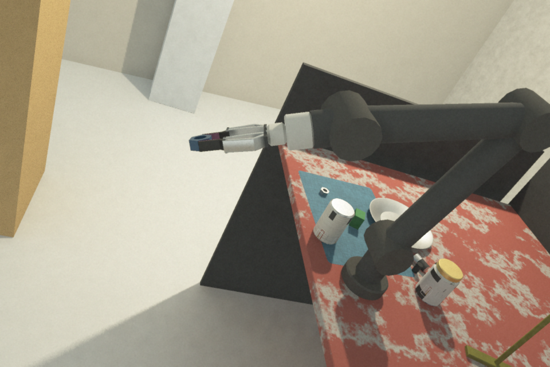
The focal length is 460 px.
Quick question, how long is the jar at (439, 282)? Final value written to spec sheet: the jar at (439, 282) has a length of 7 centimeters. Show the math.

True span = 7.0 cm (given)
So the length is 7.0 cm.
